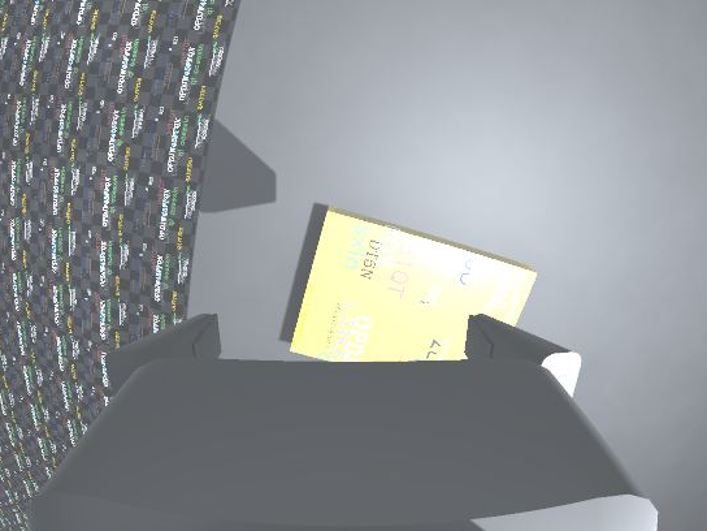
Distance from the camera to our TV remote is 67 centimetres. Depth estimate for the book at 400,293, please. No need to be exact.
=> 34 centimetres
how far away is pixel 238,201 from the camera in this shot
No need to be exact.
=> 34 centimetres
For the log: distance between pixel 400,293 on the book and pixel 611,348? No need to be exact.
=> 25 centimetres
